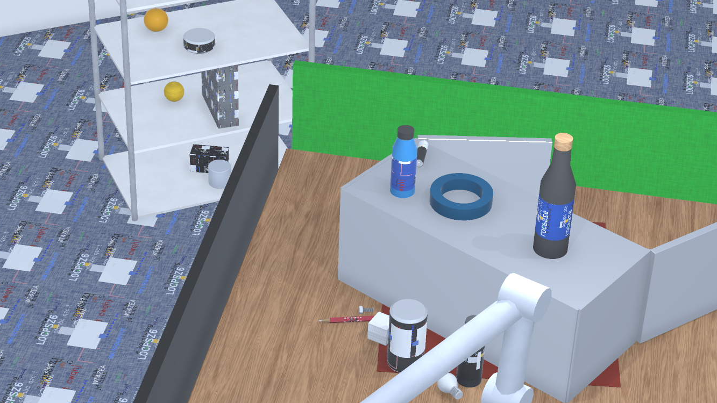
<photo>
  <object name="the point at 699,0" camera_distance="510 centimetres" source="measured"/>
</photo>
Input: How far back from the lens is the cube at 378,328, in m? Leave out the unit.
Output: 2.67
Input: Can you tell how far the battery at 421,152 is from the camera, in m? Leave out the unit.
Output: 2.77
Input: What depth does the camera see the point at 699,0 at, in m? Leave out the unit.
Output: 5.1
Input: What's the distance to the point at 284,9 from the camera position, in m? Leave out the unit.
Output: 4.98
